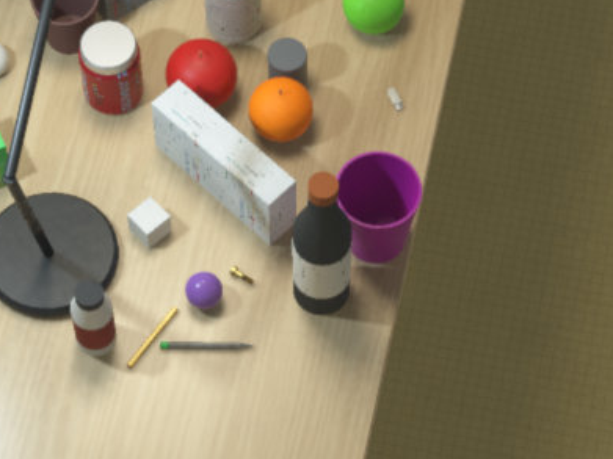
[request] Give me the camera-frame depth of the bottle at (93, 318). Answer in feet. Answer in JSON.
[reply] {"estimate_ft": 8.6}
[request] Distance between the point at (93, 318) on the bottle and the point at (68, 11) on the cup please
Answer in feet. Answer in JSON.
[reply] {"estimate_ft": 1.4}
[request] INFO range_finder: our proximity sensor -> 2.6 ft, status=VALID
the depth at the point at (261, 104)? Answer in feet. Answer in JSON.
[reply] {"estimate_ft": 9.1}
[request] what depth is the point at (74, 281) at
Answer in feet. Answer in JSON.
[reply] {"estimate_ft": 8.9}
